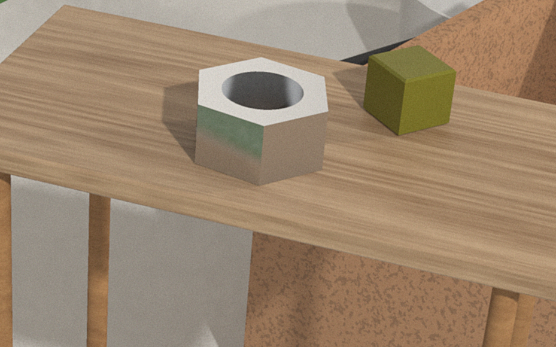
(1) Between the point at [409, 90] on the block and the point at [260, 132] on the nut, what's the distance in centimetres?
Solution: 6
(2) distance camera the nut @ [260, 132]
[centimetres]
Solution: 46
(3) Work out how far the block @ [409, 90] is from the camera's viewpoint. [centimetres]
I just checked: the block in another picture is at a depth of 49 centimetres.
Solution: 49
